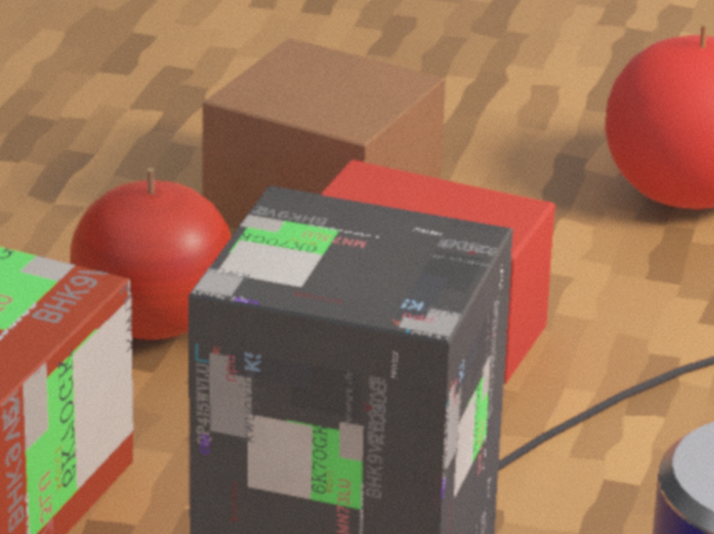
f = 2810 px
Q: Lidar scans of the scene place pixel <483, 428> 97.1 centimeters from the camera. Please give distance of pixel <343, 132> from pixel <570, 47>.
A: 29.6 centimeters
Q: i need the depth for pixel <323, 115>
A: 144.2 centimeters
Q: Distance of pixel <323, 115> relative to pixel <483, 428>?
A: 49.3 centimeters
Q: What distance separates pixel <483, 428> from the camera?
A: 97.1 centimeters
